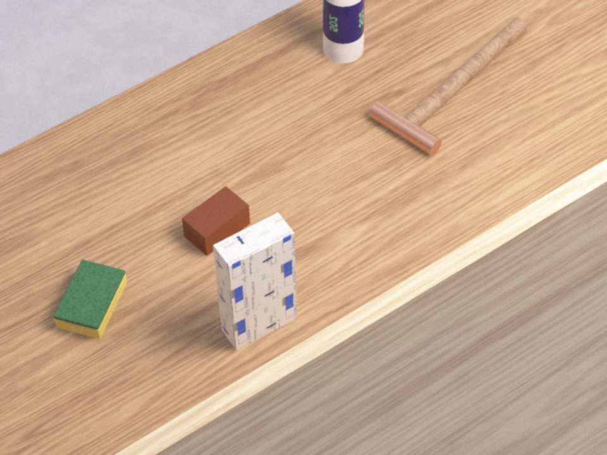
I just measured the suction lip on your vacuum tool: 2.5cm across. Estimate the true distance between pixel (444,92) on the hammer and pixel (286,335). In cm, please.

roughly 46cm

